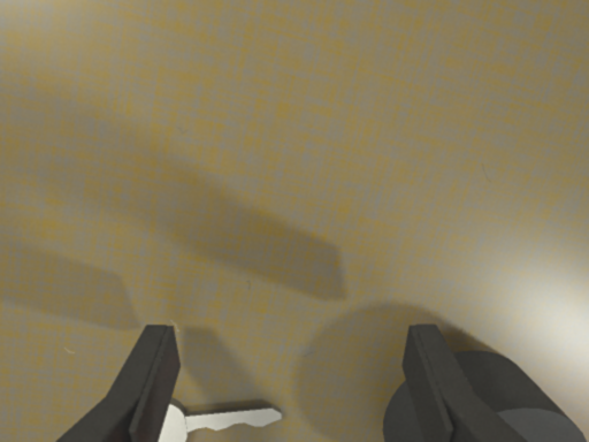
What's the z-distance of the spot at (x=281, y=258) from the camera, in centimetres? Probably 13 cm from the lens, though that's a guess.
11.8
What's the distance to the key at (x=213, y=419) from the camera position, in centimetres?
13
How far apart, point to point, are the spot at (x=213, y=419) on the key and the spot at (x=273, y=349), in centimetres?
3
